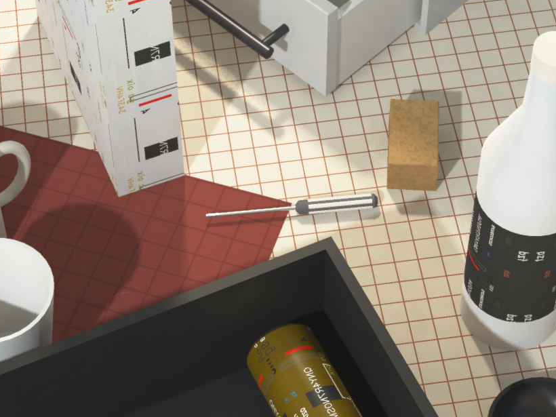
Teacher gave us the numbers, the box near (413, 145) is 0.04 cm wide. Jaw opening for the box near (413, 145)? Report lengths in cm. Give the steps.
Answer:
0.04 cm can't be right, so I'll go by the picture.
Distance from the camera ≈ 139.7 cm
Endpoints: (388, 144), (438, 145)
Size in the image = √((438 - 388)² + (145 - 144)²) = 50 px
Focal length ≈ 1740 px
Physical size = distance from the camera · size in the image / focal length = 139.7 · 50 / 1740 = 4.0 cm
